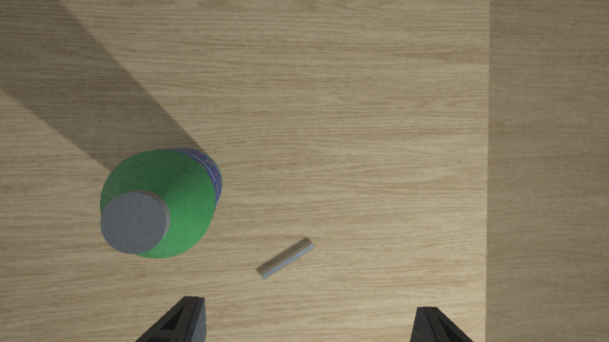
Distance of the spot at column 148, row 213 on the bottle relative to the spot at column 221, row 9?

Approximately 10.2 inches.

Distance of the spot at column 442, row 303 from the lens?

Approximately 17.6 inches.

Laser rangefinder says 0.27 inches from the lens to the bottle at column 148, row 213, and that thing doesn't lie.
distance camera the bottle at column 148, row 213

Roughly 7.9 inches. The 0.27 inches figure must have the wrong number or unit.

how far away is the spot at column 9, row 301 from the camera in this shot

Approximately 15 inches.

